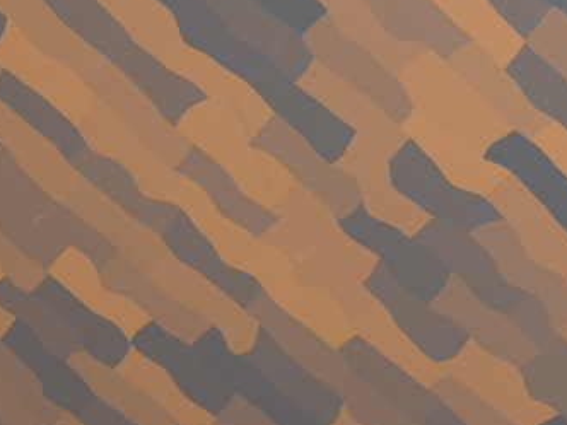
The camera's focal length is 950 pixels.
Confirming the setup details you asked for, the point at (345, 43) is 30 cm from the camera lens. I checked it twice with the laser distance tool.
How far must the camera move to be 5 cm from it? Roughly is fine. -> 25 cm
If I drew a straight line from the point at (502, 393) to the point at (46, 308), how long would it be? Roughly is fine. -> 16 cm
